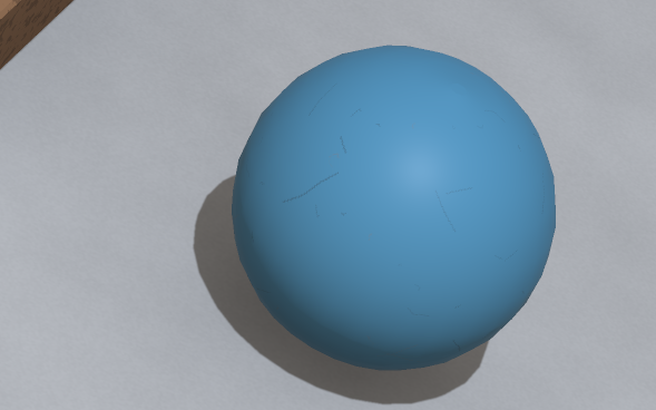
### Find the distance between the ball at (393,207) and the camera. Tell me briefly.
Estimated at 0.773 m.

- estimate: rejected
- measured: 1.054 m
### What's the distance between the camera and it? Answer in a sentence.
The camera is 1.054 m from the ball at (393,207).

